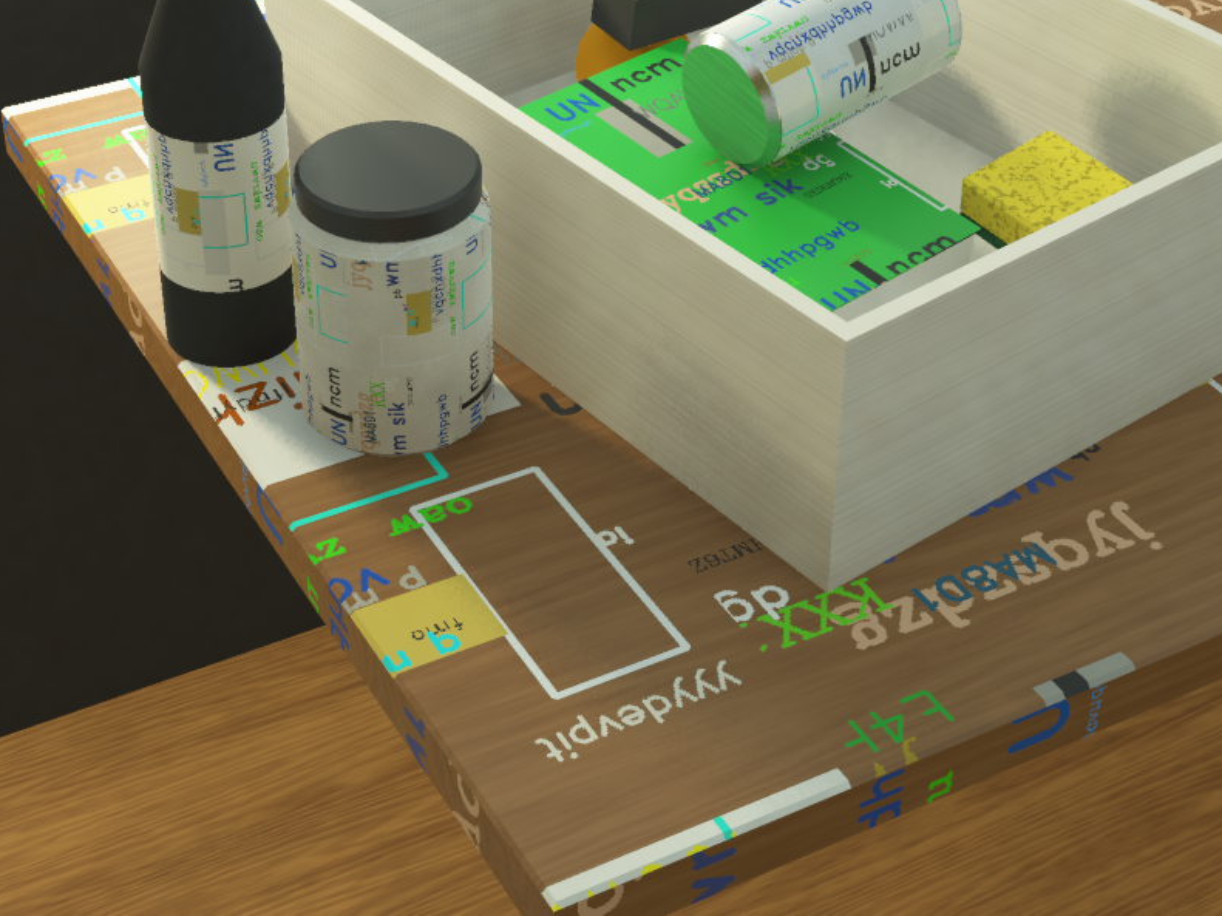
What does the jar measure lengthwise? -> The overall length of the jar works out to 13.9 cm.
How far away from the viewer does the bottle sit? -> Measured from the camera, the bottle is 102.1 cm away.
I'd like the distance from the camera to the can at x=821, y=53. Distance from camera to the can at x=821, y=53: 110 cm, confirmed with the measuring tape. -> The camera is separated from the can at x=821, y=53 by 110 cm.
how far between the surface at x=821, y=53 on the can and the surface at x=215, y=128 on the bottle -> Measured in 3D, the distance from the surface at x=821, y=53 on the can to the surface at x=215, y=128 on the bottle is 27.1 cm.
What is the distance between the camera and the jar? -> In camera coordinates, the jar has a depth of 98.9 cm.
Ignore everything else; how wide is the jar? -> The jar has a width of 8.1 cm.
